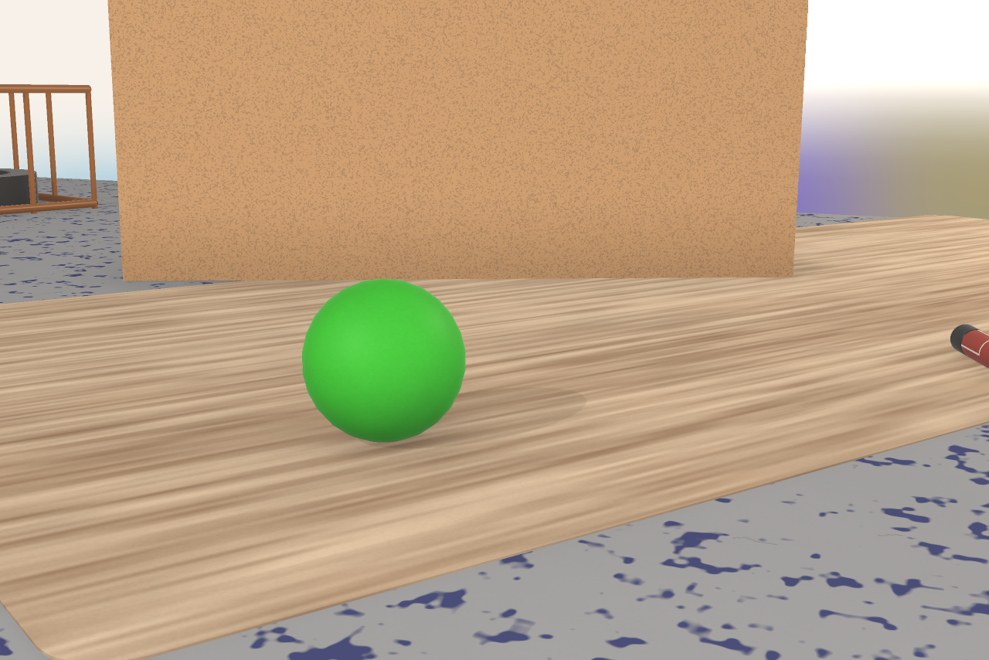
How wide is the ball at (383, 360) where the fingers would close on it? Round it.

about 4 centimetres

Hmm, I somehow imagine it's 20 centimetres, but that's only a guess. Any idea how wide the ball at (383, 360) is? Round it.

about 4 centimetres

